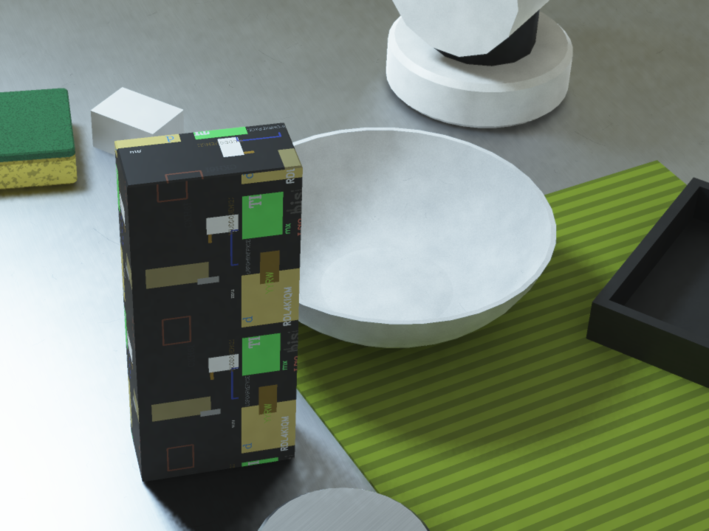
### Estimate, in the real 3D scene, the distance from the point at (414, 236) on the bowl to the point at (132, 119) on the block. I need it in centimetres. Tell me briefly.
Around 20 cm, point to point.

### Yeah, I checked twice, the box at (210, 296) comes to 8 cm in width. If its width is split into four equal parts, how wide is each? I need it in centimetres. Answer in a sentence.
It works out to 2 cm.

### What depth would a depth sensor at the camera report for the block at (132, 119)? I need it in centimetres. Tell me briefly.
102 cm.

